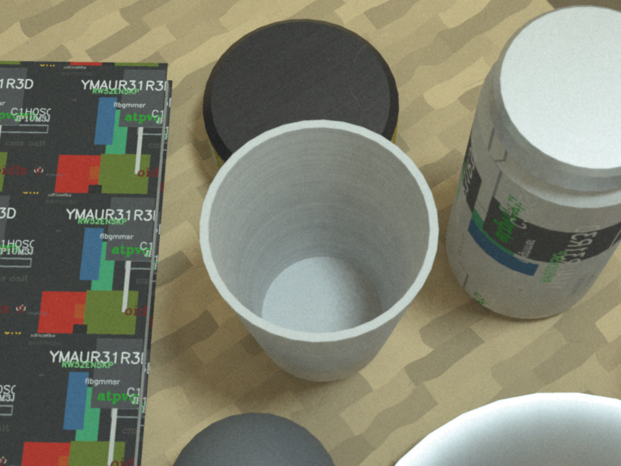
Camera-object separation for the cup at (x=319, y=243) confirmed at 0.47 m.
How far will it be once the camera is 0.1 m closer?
0.37 m
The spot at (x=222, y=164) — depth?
0.476 m
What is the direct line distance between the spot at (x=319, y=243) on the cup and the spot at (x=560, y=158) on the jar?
0.151 m
